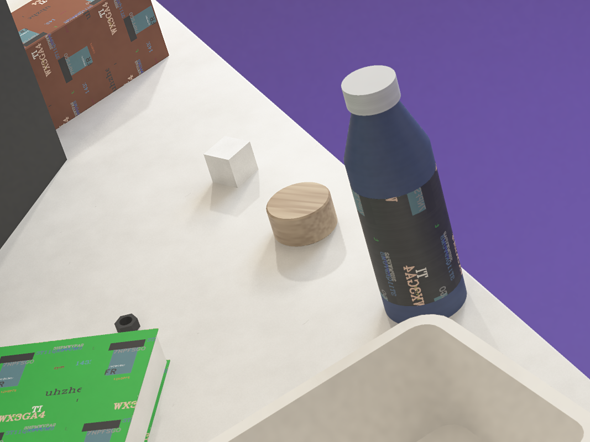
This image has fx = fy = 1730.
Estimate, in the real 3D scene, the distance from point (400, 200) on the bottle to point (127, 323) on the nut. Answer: It's about 21.4 centimetres.
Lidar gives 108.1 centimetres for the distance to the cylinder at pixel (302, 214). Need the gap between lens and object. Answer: According to the information above, 108.1 centimetres.
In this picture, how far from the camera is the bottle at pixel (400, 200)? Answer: It's 94.6 centimetres away.
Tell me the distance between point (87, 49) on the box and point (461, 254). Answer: 91.3 centimetres
